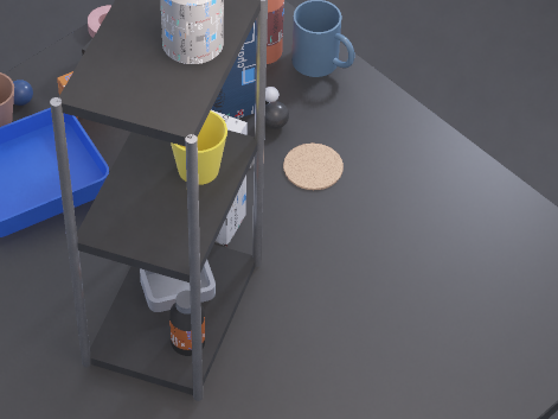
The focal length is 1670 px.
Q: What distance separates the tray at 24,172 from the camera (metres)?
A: 2.53 m
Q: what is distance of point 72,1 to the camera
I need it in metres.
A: 3.88 m
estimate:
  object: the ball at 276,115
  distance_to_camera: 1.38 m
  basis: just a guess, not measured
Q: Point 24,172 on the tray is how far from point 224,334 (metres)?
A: 0.43 m
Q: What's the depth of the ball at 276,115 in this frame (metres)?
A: 2.57 m
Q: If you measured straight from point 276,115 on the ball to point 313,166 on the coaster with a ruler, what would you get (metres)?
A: 0.1 m
